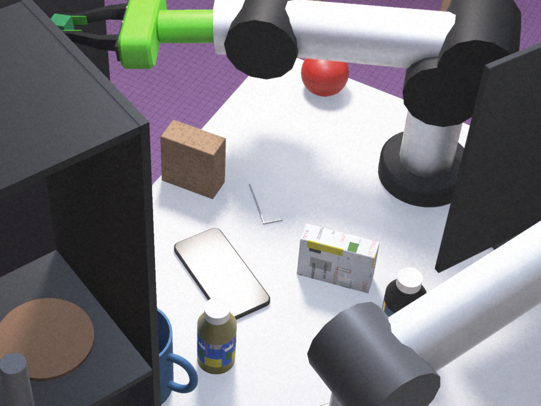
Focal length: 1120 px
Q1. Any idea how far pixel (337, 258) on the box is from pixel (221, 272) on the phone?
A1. 153mm

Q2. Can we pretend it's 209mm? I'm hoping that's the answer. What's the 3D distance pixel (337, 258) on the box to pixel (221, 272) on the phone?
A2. 153mm

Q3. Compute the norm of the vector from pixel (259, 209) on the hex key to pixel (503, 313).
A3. 593mm

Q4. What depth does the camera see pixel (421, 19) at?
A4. 1403mm

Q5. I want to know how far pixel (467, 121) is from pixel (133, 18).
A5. 1745mm

